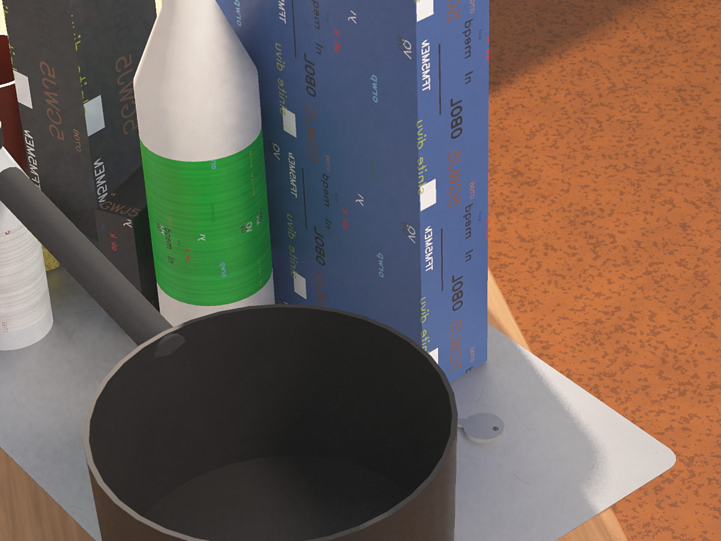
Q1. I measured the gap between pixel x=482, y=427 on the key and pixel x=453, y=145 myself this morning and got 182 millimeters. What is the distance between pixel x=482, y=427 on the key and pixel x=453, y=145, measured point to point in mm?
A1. 182

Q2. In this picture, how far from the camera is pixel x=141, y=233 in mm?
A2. 1280

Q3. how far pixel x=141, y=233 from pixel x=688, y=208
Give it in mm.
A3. 1603

